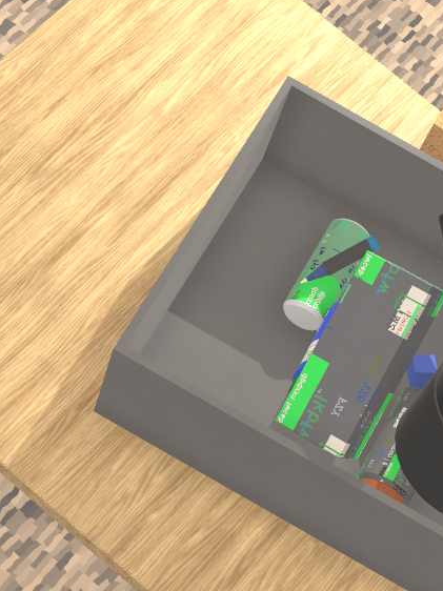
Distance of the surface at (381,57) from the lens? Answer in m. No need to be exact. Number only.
3.2
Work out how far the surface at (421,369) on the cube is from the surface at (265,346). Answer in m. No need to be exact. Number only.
0.2
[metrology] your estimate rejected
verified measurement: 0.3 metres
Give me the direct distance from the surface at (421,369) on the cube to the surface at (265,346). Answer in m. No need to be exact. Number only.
0.3
